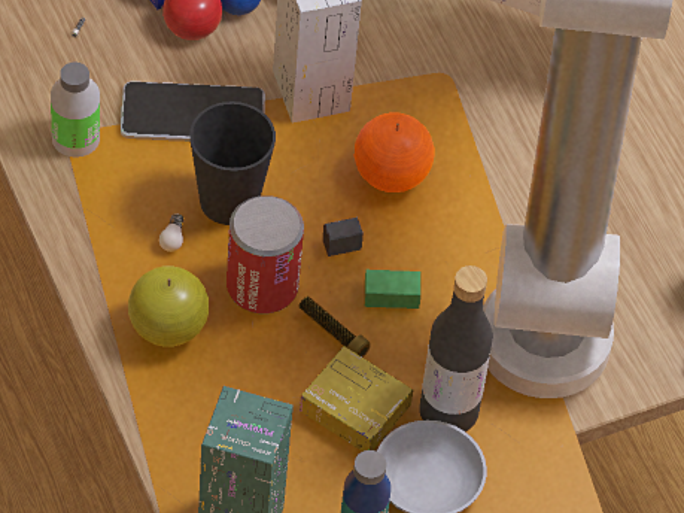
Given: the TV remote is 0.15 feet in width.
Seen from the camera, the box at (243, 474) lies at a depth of 9.3 feet.
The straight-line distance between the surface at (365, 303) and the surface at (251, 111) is 0.7 feet.
